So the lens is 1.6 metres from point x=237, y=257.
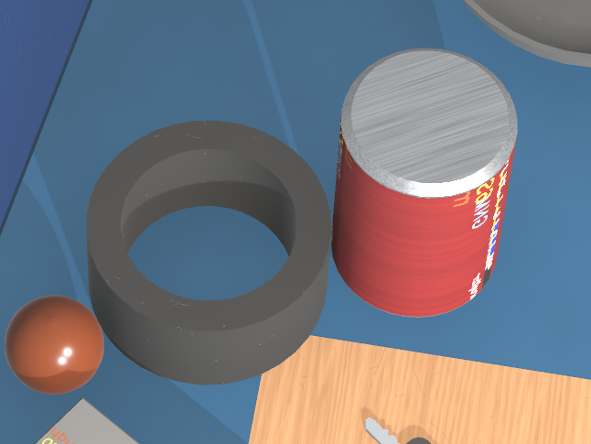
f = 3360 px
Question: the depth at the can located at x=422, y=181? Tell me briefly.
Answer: 1.5 metres from the camera.

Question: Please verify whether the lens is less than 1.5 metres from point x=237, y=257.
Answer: No

